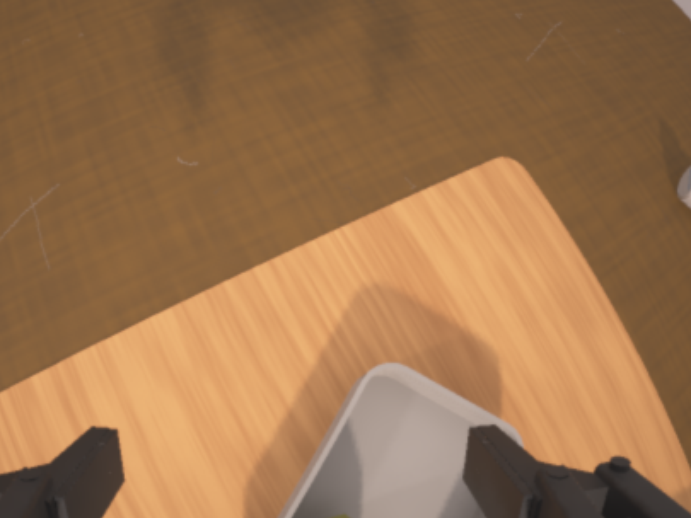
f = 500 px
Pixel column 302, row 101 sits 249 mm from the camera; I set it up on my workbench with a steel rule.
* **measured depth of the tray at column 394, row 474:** 185 mm
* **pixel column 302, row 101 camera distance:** 249 mm
